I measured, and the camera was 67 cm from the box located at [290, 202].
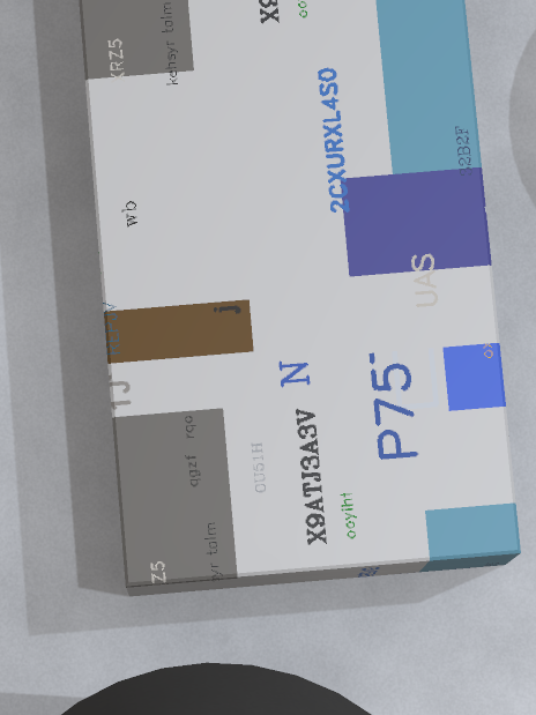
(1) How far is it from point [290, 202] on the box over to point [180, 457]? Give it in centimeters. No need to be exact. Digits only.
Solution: 7
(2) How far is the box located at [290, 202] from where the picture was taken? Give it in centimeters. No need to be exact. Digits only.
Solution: 67
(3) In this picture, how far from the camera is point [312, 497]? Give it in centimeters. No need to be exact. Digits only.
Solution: 66
